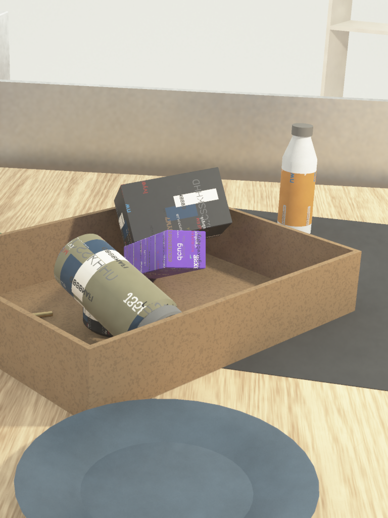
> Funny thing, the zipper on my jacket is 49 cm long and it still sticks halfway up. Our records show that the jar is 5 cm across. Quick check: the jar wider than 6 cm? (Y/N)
N
